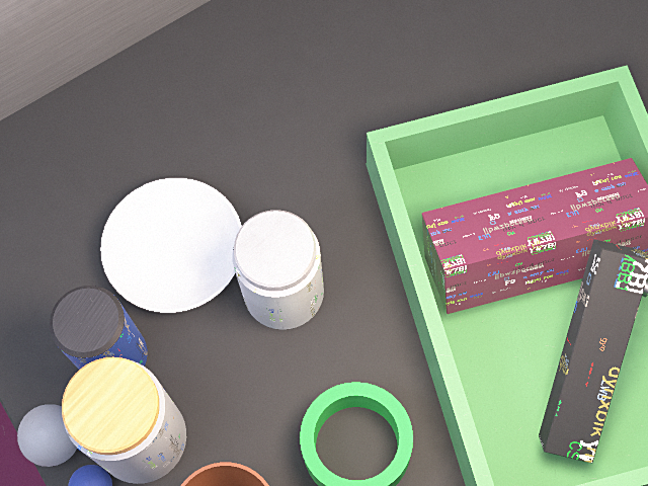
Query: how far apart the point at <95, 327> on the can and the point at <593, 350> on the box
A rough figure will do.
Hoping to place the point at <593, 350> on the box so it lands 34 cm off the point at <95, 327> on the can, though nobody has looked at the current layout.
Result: 43 cm
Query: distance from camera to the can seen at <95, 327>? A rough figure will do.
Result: 98 cm
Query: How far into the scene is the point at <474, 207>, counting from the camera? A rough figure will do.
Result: 106 cm
